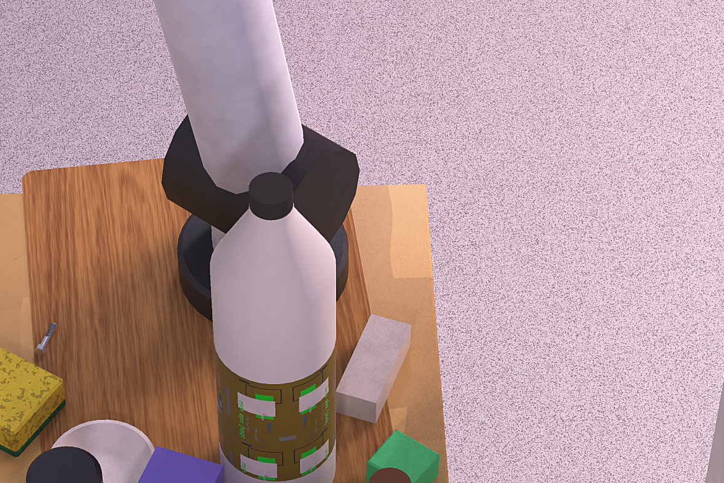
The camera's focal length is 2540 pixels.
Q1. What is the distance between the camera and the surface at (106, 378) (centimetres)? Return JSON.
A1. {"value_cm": 200}

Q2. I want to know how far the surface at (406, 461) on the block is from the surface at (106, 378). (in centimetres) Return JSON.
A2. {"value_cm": 26}

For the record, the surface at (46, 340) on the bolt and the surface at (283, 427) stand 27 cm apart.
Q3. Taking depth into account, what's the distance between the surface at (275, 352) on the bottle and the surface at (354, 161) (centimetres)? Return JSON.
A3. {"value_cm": 25}

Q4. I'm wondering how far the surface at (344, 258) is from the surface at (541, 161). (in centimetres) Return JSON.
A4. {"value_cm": 114}

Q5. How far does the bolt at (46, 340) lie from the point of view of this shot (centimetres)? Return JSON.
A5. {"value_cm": 200}

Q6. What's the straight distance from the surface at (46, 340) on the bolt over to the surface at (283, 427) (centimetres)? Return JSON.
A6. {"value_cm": 27}

